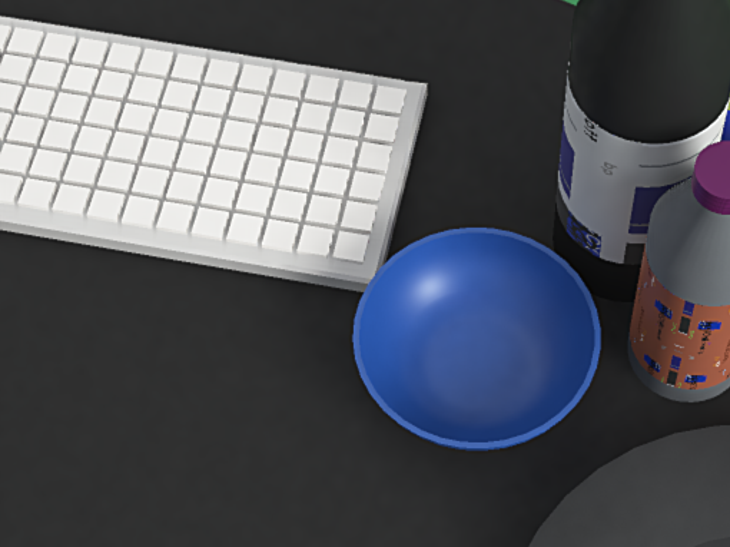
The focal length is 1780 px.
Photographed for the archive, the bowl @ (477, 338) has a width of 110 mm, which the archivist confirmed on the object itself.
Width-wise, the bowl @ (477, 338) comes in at 110 mm.
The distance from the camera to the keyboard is 869 mm.
